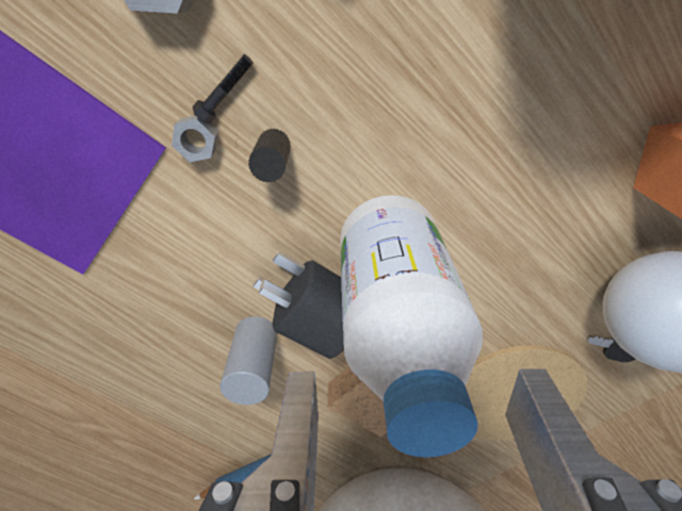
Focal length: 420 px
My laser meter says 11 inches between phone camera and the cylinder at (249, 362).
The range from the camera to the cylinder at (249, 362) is 11 inches.
